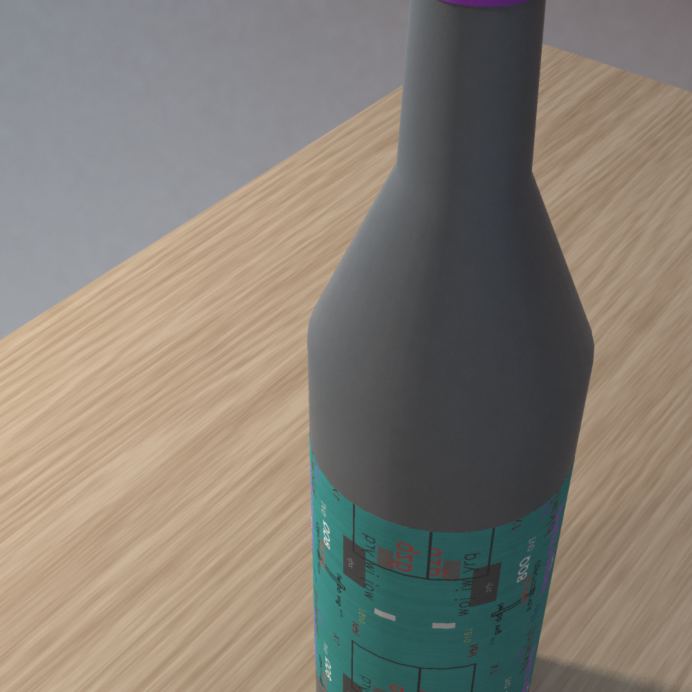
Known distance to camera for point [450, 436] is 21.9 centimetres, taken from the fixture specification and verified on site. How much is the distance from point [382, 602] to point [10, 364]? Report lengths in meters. 0.252
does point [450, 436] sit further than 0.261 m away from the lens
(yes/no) No.
